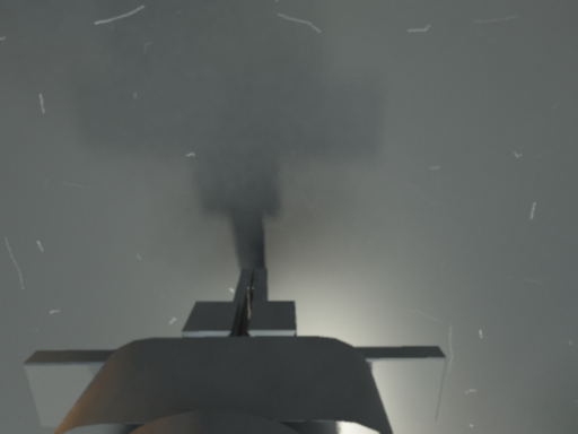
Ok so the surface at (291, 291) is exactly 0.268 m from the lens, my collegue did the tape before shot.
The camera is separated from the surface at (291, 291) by 0.268 m.
